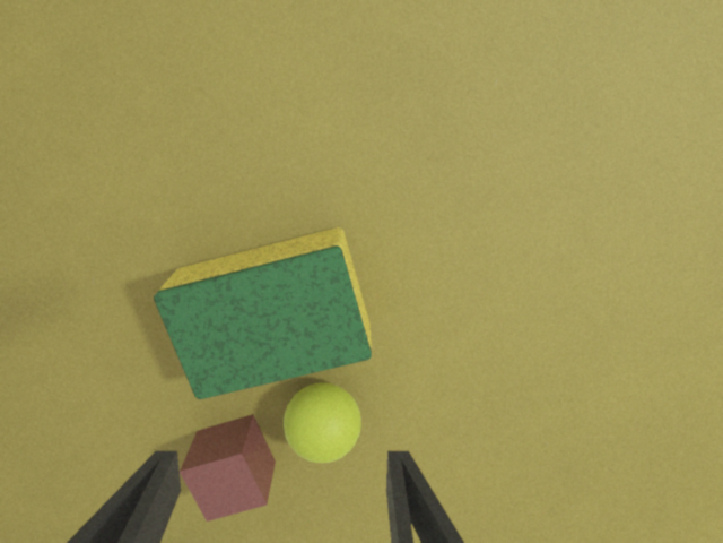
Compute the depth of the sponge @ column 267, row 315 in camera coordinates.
I'd say 9.9 inches.
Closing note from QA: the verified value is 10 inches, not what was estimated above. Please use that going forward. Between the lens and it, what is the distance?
That's 10 inches.
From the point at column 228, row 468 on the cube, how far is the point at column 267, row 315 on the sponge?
I get 3.5 inches.
